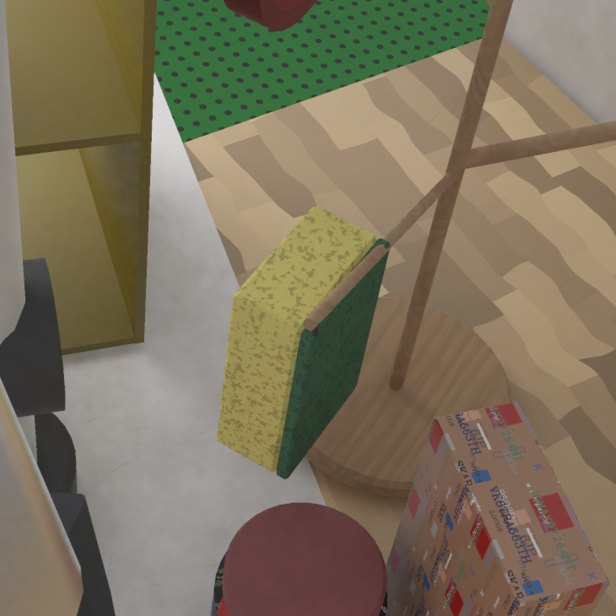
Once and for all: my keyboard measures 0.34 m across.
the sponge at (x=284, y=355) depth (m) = 0.545
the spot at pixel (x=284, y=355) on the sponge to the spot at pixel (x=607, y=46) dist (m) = 0.494
